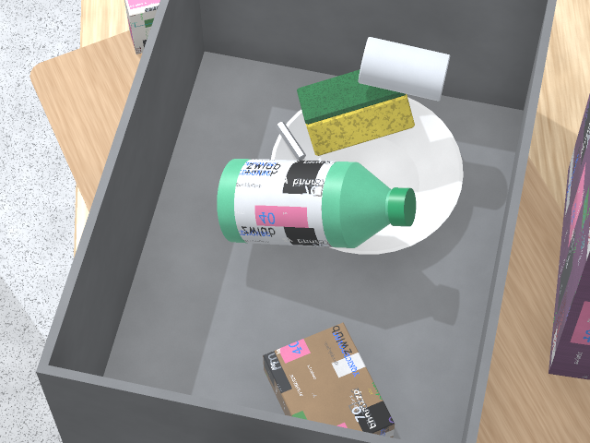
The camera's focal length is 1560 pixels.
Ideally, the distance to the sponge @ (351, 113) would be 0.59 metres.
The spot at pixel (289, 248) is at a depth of 1.29 metres.
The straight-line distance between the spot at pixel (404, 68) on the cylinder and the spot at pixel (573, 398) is 0.29 metres.
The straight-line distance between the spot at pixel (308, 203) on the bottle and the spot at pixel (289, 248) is 0.1 metres.
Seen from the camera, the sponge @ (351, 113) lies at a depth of 1.27 metres.
